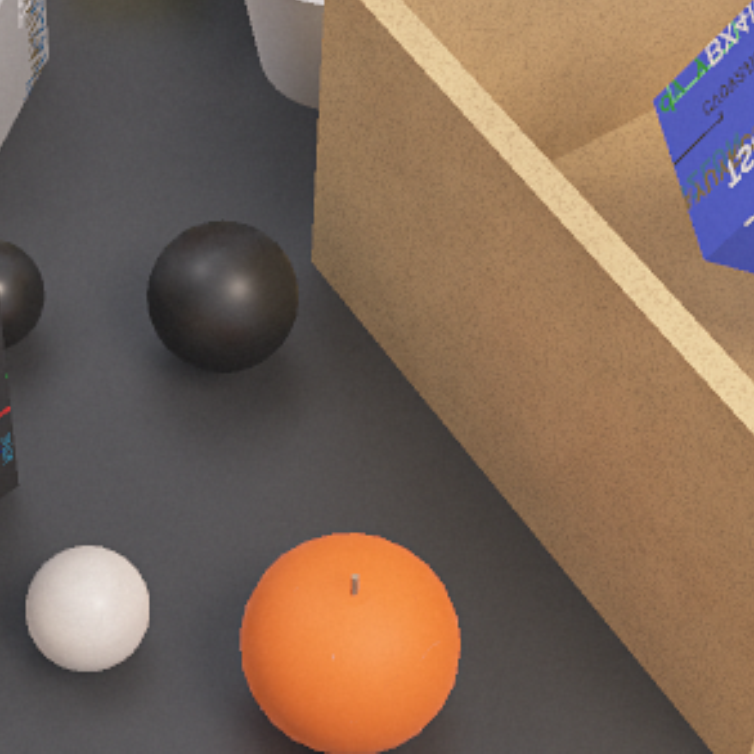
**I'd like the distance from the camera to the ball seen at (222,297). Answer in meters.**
0.948m.

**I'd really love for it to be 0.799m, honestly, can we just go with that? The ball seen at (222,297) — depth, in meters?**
0.948m.

